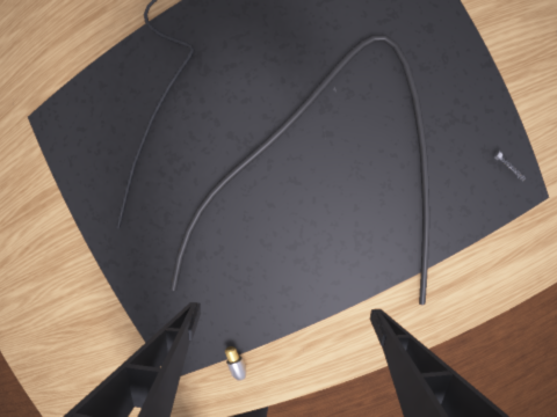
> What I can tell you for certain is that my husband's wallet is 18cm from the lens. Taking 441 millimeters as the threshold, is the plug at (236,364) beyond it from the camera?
No.
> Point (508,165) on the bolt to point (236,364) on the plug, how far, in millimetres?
317 millimeters.
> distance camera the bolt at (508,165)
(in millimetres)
299 millimeters.
